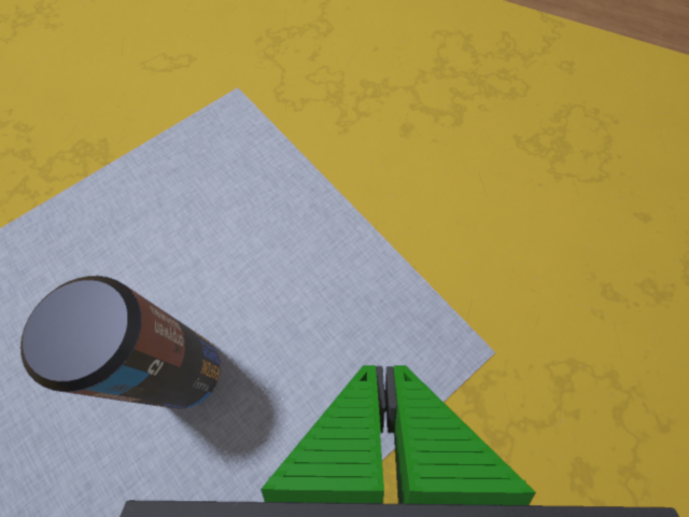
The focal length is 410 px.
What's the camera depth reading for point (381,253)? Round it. Somewhere near 13 inches.
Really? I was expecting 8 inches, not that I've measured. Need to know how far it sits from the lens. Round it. Estimated at 13 inches.
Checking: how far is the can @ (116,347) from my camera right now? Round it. 7 inches or so.
